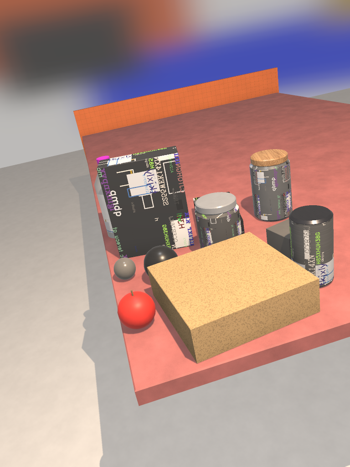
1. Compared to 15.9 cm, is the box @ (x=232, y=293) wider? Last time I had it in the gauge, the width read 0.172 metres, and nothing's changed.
Yes.
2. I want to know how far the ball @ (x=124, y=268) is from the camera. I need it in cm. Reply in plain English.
Measured from the camera, the ball @ (x=124, y=268) is 60.9 cm away.
